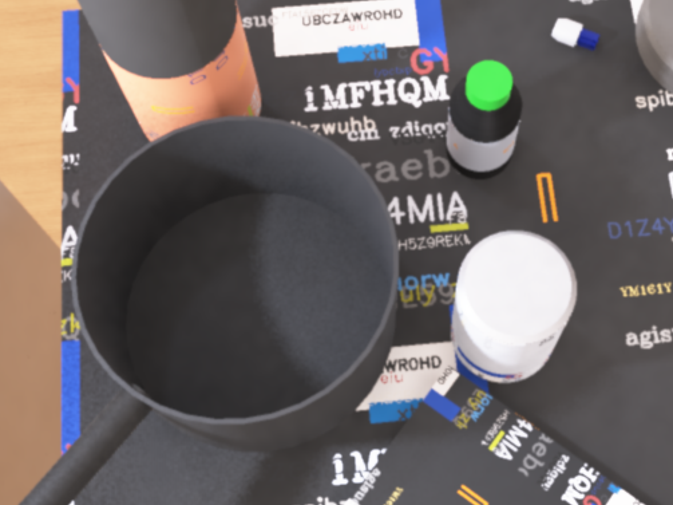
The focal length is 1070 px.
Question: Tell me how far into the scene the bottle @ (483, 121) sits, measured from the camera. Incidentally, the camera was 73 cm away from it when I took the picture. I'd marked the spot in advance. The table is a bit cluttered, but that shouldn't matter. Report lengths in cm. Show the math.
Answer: Depth ~ 73.0 cm (as stated)
No estimate is needed, so the answer is 73.0 cm.
